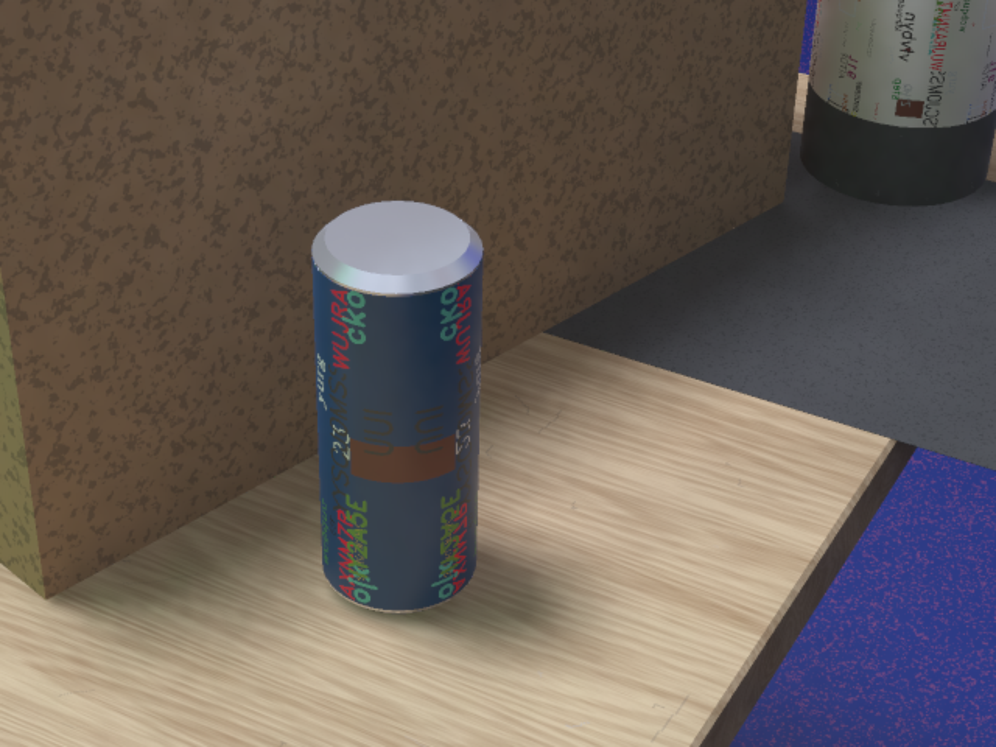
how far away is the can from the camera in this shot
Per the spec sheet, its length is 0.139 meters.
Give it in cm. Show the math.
True size = 13.9 cm (your figure)
Endpoints: (397, 201), (397, 612)
Size in the image = 612 - 201 = 411 px
Focal length ≈ 2020 px
Distance = focal length * true size / size in the image = 2020 * 13.9 / 411 = 68.3 cm
